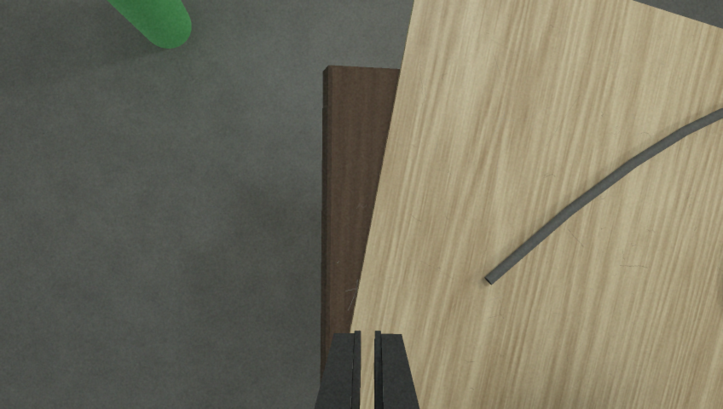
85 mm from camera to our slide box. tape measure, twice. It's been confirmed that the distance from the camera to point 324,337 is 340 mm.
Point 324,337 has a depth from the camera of 340 mm.
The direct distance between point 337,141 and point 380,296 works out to 113 mm.
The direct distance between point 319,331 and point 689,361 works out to 957 mm.
